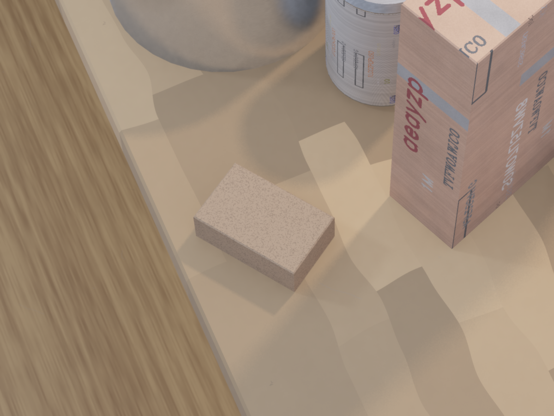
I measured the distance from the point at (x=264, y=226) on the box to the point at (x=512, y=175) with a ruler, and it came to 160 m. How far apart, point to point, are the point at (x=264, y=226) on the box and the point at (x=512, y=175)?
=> Roughly 156 mm. The 160 m figure must have the wrong number or unit.
